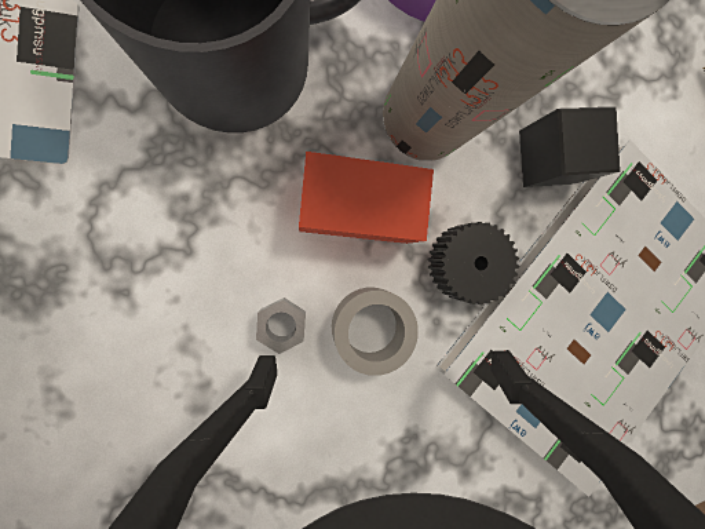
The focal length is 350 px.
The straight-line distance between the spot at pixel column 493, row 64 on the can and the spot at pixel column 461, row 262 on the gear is 10.7 centimeters.
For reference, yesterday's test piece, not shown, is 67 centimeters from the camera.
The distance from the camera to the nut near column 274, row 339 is 19.3 centimeters.
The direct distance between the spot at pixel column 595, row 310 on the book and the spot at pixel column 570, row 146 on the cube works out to 10.2 centimeters.
